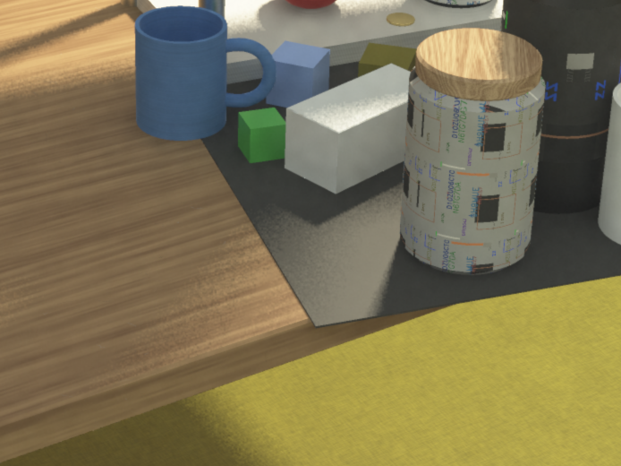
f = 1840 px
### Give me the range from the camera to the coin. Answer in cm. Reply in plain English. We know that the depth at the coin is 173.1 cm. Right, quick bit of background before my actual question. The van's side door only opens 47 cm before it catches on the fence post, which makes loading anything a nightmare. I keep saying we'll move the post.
According to the information above, 173.1 centimeters.

